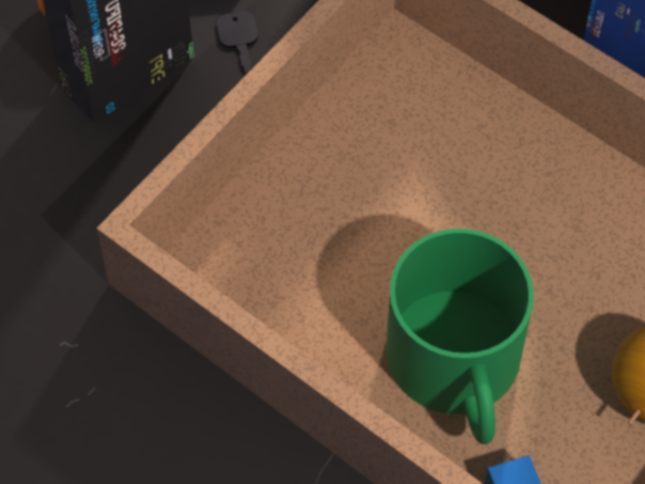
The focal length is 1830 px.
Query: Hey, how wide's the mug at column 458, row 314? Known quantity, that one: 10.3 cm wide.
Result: 10.3 cm
